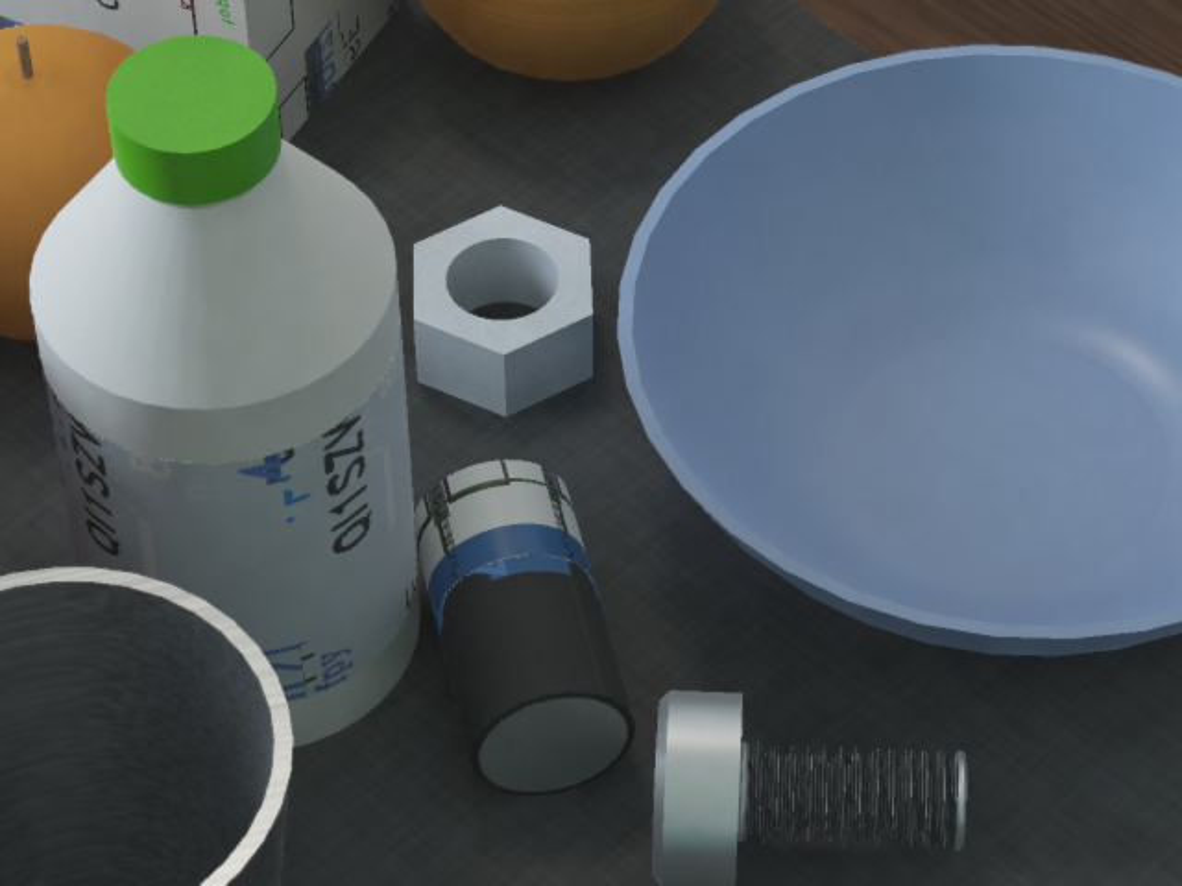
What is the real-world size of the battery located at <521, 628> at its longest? 69 mm
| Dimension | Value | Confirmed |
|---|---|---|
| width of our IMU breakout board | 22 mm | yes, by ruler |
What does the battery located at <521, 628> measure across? 33 mm
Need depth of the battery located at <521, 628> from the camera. 716 mm
